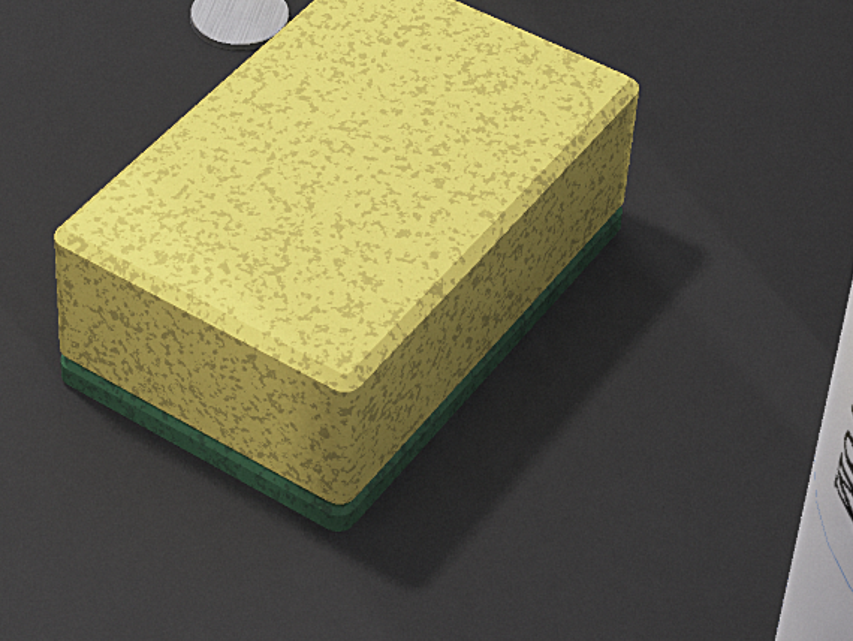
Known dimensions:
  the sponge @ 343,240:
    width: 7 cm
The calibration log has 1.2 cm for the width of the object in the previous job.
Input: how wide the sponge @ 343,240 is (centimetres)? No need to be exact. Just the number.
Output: 7
